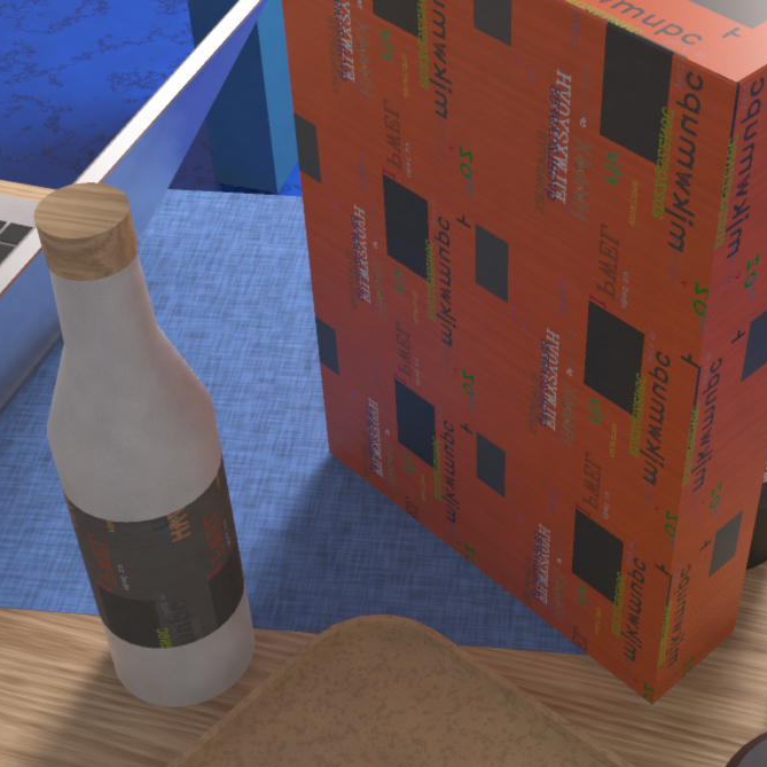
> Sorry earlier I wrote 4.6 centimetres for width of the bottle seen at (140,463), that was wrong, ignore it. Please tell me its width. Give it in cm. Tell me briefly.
For the bottle seen at (140,463), the width is 5.8 cm.
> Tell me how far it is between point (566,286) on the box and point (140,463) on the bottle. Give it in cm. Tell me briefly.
Point (566,286) on the box and point (140,463) on the bottle are 16 cm apart.
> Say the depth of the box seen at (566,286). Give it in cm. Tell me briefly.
The box seen at (566,286) has a depth from the camera of 50.5 cm.
